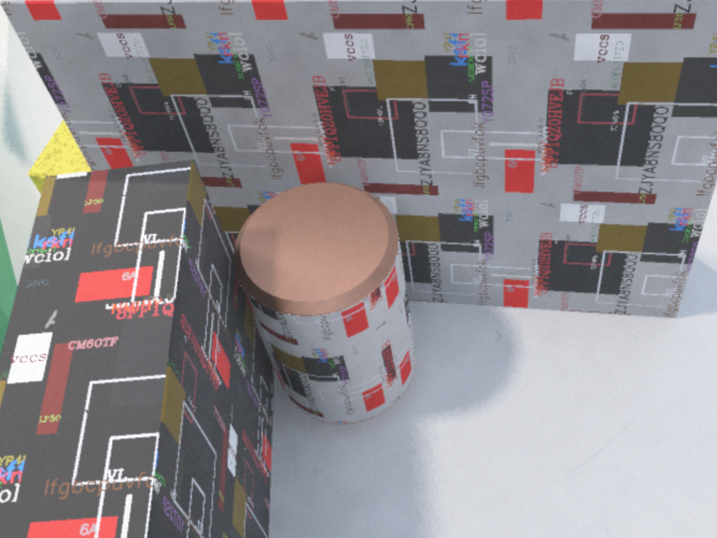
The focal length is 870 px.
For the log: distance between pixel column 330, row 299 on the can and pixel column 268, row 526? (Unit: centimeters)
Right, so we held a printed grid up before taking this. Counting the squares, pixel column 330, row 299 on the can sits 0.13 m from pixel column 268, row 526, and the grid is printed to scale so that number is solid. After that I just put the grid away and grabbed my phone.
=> 13 cm.
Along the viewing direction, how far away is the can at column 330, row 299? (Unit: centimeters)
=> 36.6 cm.
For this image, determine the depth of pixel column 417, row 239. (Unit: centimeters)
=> 44.7 cm.
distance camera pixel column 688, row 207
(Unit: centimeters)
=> 39.5 cm.
